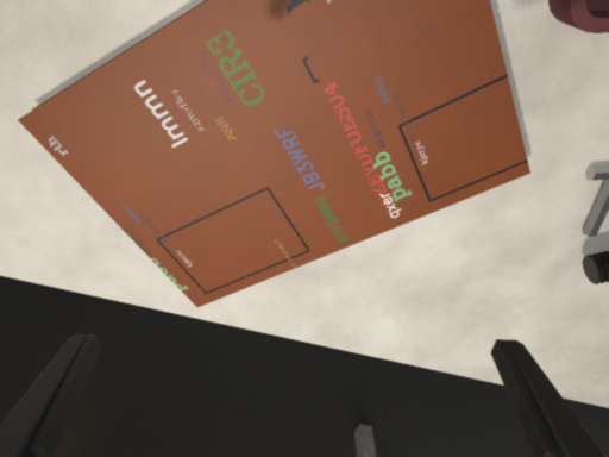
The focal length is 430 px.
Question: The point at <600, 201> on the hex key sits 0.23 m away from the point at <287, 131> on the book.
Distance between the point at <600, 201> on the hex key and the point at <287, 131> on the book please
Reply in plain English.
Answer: Straight line: 0.23 m.

